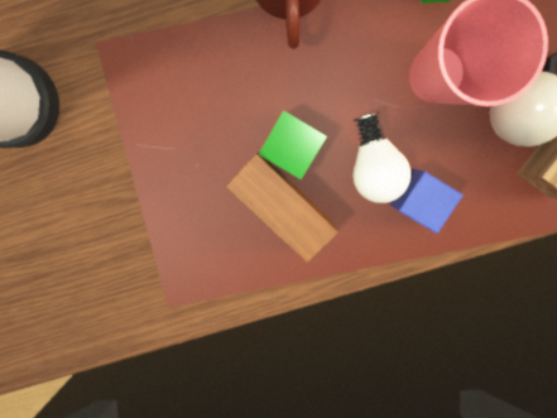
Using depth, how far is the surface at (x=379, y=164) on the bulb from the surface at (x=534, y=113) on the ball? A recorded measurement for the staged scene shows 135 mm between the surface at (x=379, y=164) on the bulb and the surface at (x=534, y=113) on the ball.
It comes to 135 mm.
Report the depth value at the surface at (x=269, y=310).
The depth is 444 mm.
